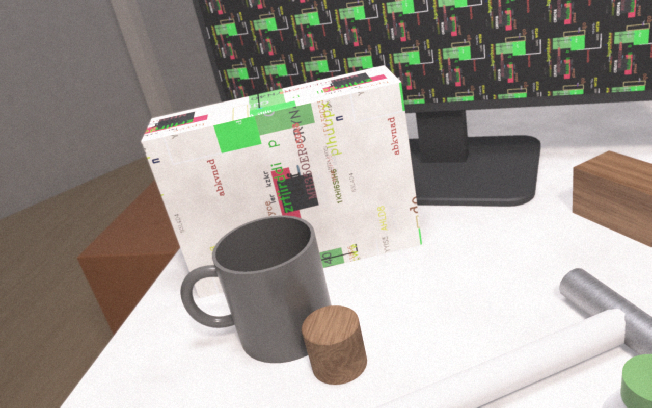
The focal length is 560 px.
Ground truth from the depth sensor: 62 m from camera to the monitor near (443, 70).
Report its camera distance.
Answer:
I think there's been a mix-up: it looks like 62.5 centimeters, not 62 m.
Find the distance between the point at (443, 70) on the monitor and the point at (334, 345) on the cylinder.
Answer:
35.8 centimeters.
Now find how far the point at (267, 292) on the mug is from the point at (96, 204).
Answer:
290.4 centimeters.
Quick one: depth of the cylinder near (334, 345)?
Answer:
40.1 centimeters.
